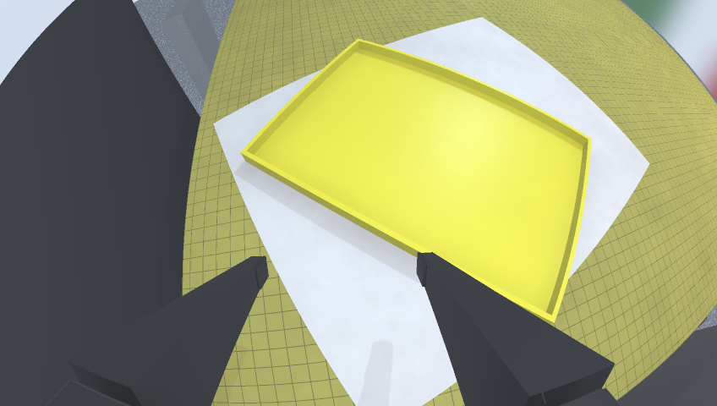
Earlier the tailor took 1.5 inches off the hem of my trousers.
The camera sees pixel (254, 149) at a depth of 10.4 inches.
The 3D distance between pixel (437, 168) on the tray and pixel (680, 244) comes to 12.7 inches.
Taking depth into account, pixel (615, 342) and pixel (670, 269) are 4.9 inches apart.
